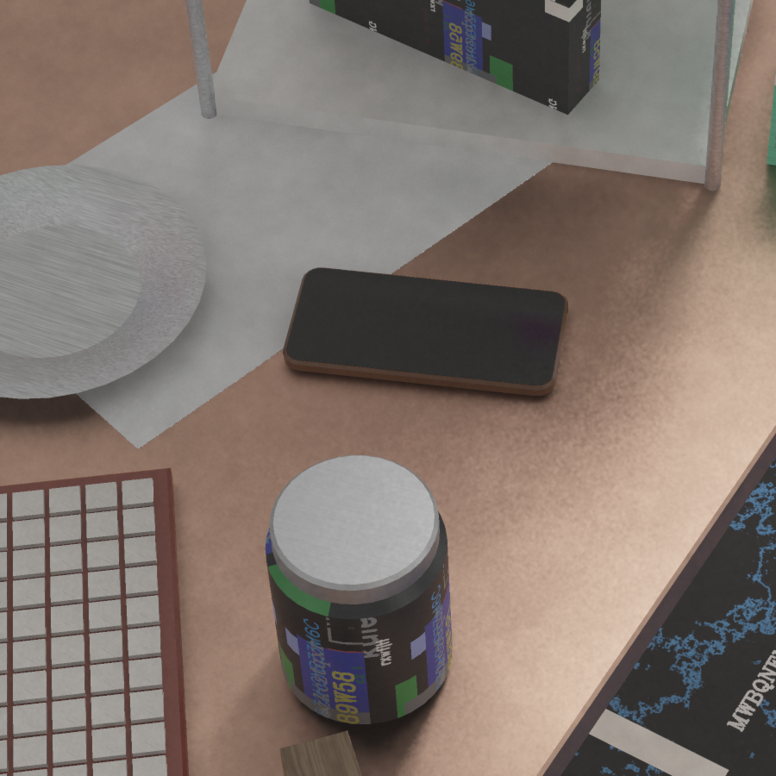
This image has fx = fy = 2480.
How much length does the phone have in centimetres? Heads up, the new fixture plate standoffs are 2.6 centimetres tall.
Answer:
15.3 centimetres
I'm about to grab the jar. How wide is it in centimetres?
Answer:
8.4 centimetres
